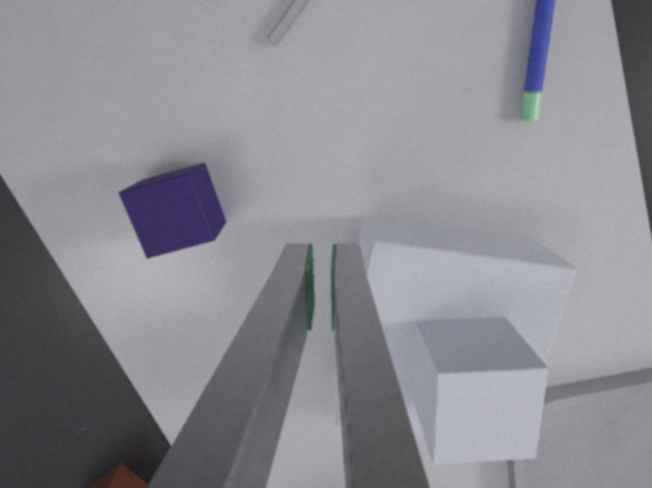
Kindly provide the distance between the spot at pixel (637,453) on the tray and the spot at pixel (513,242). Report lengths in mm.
My estimate is 160 millimetres.
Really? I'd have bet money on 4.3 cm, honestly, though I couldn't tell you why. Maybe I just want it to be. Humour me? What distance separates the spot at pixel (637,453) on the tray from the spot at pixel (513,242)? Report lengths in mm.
That's roughly 160 millimetres.
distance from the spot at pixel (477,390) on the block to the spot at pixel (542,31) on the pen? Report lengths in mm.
Around 145 millimetres.
